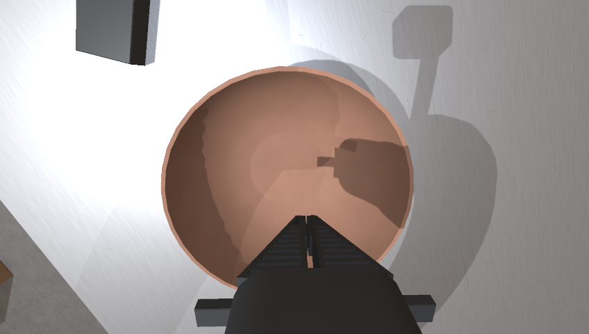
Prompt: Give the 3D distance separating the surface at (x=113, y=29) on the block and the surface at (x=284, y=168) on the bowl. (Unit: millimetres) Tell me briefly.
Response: 179 mm

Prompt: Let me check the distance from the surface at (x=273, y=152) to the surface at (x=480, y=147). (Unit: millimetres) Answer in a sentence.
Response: It's about 213 mm.

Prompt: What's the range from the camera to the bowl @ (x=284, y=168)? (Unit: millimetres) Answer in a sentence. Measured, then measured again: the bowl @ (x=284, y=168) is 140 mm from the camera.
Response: The depth is 140 mm.

